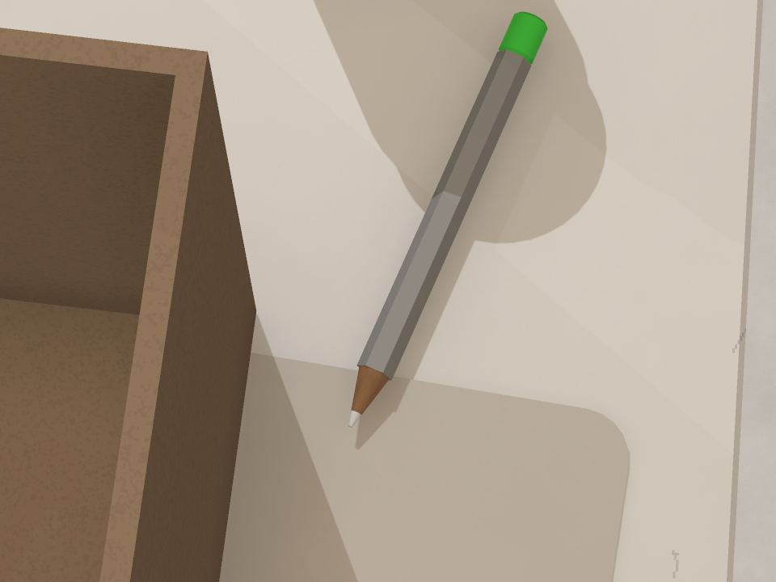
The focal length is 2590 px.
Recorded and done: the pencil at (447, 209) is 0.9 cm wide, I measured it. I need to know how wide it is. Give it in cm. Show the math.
True size = 0.9 cm (from the question)
There's nothing to calculate: the width is 0.9 cm.
